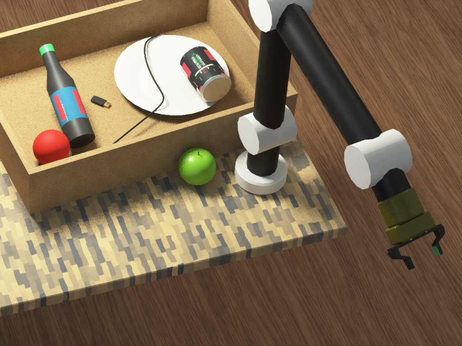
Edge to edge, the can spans 7 centimeters.
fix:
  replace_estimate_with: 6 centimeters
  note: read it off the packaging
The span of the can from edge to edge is 6 centimeters.
